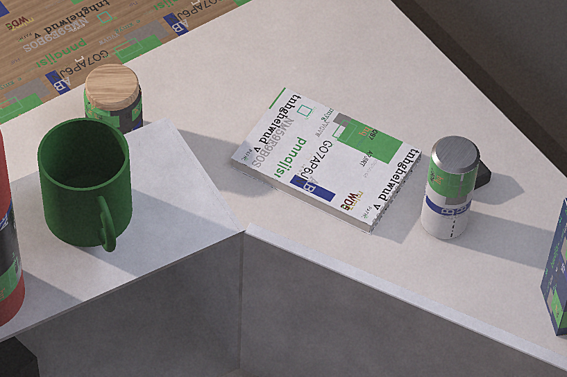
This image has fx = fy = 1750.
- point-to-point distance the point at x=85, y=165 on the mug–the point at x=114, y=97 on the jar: 0.3 m
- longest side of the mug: 0.13 m
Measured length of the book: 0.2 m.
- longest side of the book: 0.2 m
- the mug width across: 0.09 m
